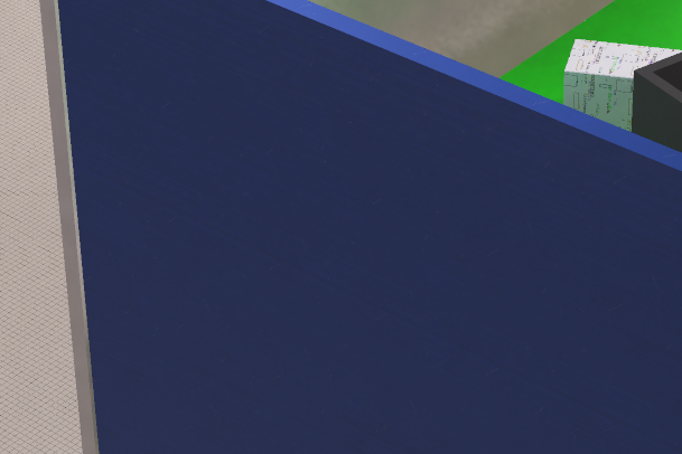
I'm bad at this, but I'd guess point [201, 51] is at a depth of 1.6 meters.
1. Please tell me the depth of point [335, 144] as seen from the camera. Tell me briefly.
The depth of point [335, 144] is 2.2 meters.
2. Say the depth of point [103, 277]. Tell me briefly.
Measured from the camera, point [103, 277] is 2.5 meters away.
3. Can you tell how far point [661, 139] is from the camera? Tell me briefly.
Measured from the camera, point [661, 139] is 2.6 meters away.
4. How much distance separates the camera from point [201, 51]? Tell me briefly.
The range from the camera to point [201, 51] is 2.2 meters.
